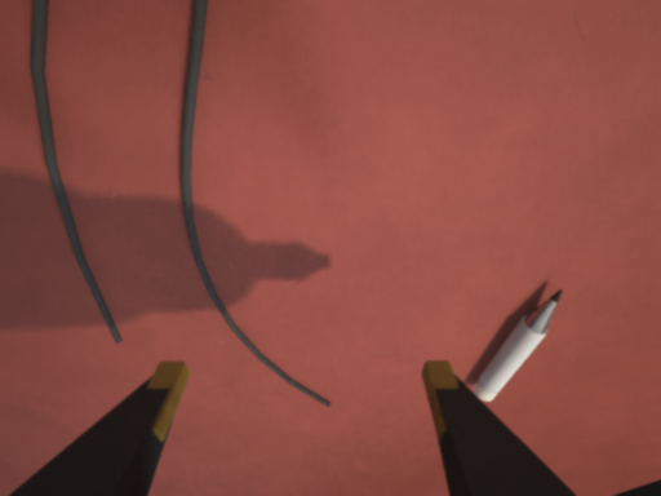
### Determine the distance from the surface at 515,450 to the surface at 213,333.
~16.1cm

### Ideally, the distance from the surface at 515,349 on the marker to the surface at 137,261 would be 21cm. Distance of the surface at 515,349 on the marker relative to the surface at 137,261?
~20.8cm

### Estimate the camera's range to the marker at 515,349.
~17.1cm

